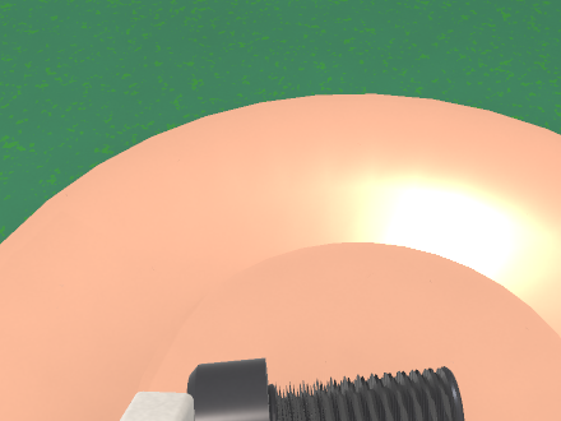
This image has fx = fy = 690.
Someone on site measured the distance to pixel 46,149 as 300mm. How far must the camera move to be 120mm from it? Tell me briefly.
Going by the figure you gave, it's 180mm.

